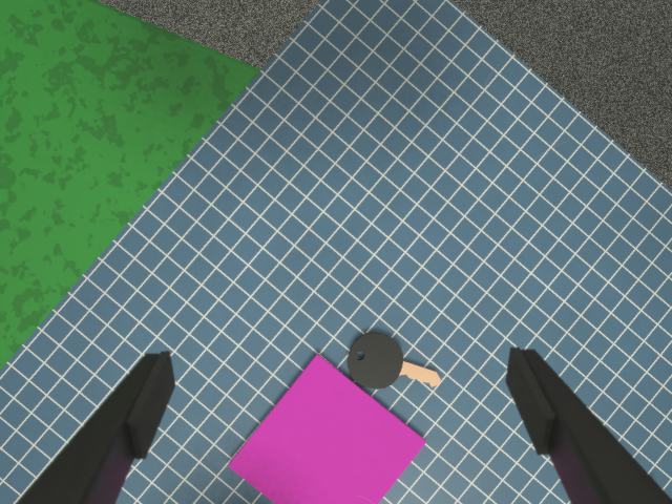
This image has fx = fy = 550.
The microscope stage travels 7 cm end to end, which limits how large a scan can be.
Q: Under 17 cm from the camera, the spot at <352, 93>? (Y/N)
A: N
